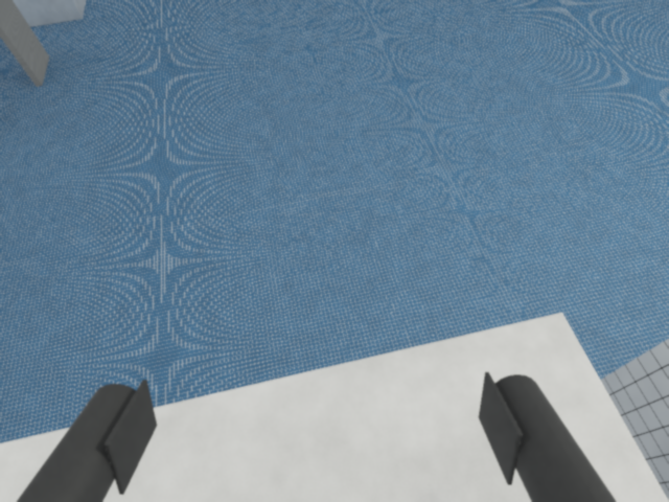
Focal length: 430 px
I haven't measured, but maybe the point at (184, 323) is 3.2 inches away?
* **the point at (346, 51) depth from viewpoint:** 88.2 inches
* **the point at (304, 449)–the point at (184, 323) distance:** 46.4 inches
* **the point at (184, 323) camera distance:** 56.6 inches
